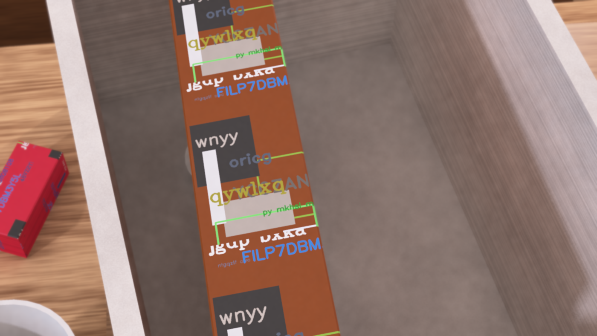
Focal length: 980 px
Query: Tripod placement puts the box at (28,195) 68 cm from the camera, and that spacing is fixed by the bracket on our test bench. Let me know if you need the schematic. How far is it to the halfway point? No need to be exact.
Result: 34 cm
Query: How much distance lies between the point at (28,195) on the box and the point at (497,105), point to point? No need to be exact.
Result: 32 cm
